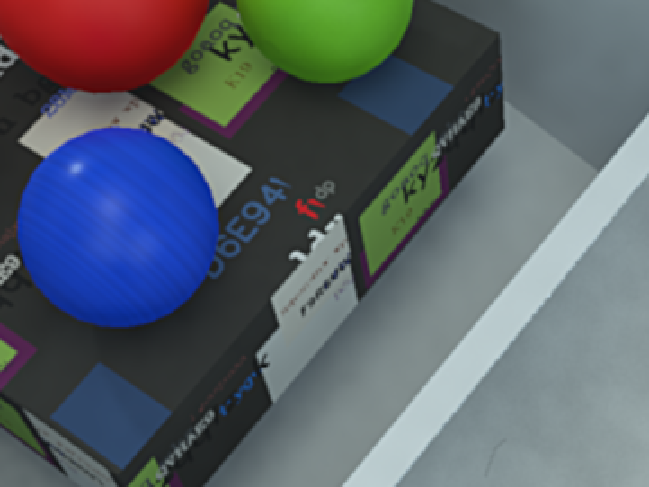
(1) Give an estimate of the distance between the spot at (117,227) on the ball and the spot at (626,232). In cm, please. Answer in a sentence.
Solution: The distance is about 27.2 cm.
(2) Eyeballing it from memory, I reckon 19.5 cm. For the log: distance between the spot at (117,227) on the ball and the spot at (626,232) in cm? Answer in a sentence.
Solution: It comes to 27.2 cm.
